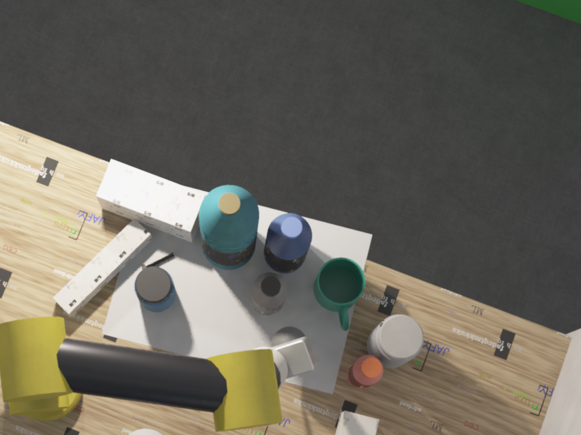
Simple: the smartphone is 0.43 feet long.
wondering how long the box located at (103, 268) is 0.6 feet
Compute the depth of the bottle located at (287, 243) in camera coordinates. 6 feet
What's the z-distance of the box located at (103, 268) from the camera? 6.5 feet
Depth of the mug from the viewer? 6.6 feet
